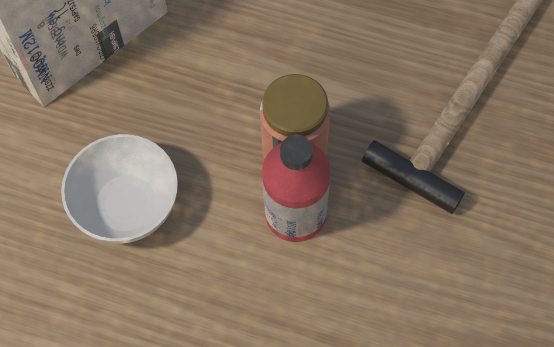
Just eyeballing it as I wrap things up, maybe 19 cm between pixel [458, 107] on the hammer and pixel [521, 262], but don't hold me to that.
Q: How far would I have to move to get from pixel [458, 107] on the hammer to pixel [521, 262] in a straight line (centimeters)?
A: 17.7 cm
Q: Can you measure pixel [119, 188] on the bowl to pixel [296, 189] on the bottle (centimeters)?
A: Around 22.7 cm.
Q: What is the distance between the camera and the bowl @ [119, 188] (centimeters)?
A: The bowl @ [119, 188] sits about 104.3 cm away.
